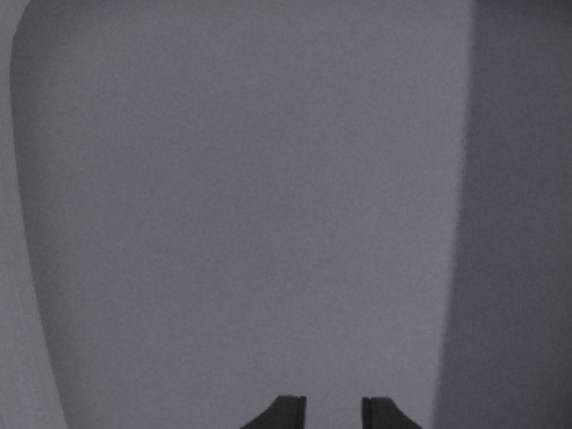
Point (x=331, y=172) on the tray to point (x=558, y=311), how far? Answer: around 111mm
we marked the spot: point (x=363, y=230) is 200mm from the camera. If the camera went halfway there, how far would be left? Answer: 100mm
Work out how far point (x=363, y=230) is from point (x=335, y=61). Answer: around 63mm
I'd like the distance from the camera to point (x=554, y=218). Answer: around 194mm
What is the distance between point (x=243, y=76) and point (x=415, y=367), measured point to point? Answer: around 135mm
